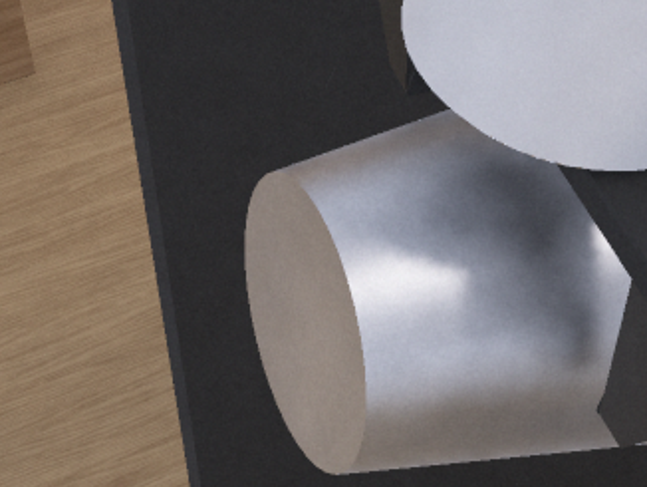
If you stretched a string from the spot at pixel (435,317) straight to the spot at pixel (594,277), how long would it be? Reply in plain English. The straight-line distance between the spot at pixel (435,317) and the spot at pixel (594,277) is 3.1 cm.
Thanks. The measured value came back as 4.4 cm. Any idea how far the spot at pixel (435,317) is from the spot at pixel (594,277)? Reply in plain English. The direct distance between the spot at pixel (435,317) and the spot at pixel (594,277) works out to 4.4 cm.
